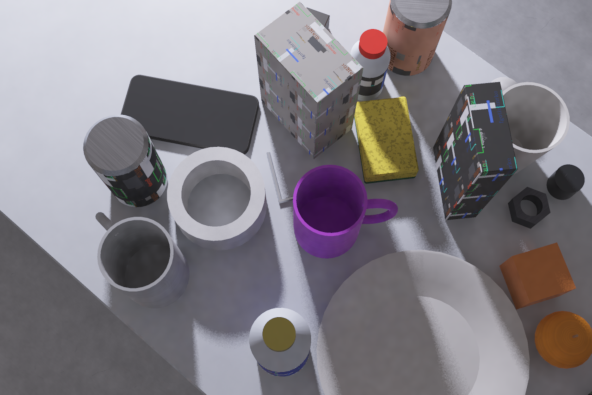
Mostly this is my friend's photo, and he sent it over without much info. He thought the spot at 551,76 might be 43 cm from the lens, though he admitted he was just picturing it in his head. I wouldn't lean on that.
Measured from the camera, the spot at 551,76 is 166.8 cm away.
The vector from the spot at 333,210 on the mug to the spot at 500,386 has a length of 26 cm.
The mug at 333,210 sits 84.6 cm from the camera.
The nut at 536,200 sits 84 cm from the camera.
